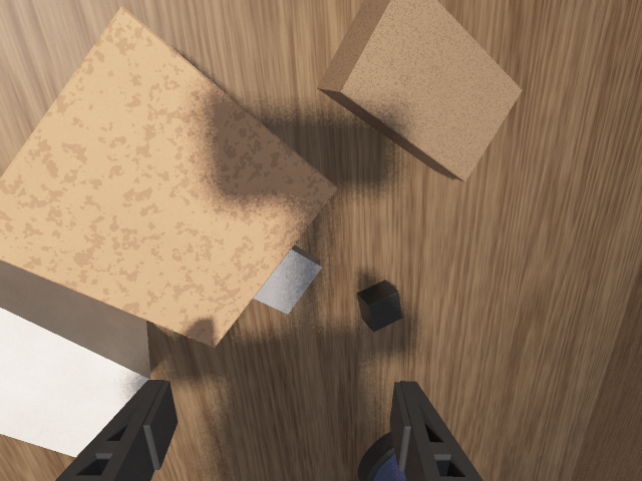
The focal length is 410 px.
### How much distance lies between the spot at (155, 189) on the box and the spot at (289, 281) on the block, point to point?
Roughly 5.6 inches

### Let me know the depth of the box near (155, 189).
Roughly 6.1 inches

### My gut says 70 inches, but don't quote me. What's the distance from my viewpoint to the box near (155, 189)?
Roughly 6.1 inches

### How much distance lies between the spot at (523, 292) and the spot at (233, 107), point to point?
Roughly 15.5 inches

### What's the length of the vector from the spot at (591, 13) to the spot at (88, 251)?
Roughly 15.8 inches

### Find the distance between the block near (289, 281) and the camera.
Roughly 11.1 inches

